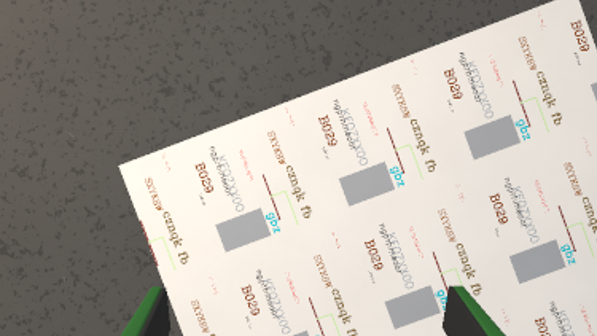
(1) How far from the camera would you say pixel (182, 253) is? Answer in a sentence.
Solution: The range from the camera to pixel (182, 253) is 24.4 centimeters.
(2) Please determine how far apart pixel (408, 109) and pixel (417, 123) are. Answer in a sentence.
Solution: Pixel (408, 109) and pixel (417, 123) are 1.1 centimeters apart.
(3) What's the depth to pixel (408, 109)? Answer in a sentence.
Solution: Measured from the camera, pixel (408, 109) is 24.8 centimeters away.
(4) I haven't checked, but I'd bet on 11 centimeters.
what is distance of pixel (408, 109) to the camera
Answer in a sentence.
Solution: The z-distance from the camera to pixel (408, 109) is 24.8 centimeters.
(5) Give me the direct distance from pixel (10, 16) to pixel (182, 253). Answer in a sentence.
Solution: Between pixel (10, 16) and pixel (182, 253), the distance is 18 centimeters.
